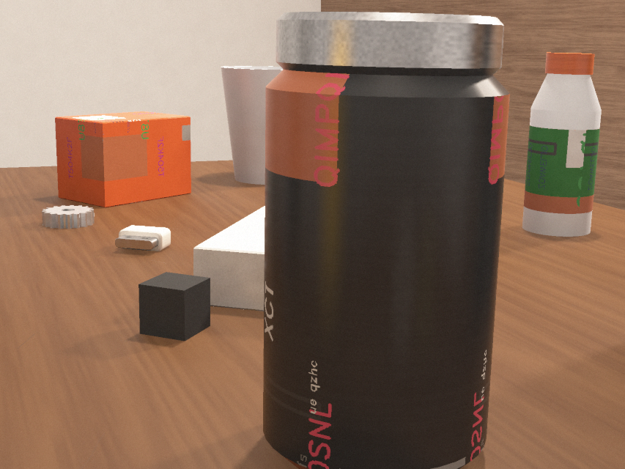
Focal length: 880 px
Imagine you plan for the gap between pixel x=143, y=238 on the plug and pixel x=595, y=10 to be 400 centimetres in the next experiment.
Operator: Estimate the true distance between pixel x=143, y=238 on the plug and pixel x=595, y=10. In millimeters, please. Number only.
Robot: 3727
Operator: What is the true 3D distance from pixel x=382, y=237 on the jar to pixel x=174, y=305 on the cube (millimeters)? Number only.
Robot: 156
